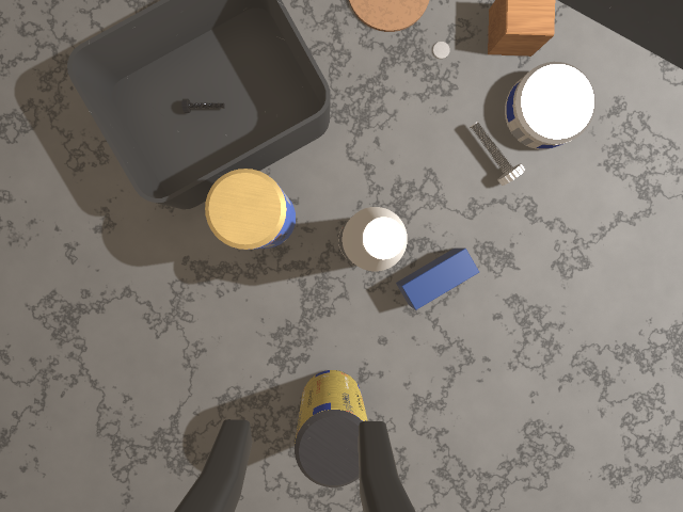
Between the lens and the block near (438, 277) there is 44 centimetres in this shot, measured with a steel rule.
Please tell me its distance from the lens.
44 centimetres.
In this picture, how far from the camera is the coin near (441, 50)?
That's 47.1 centimetres.
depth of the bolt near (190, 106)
Depth: 45.2 centimetres.
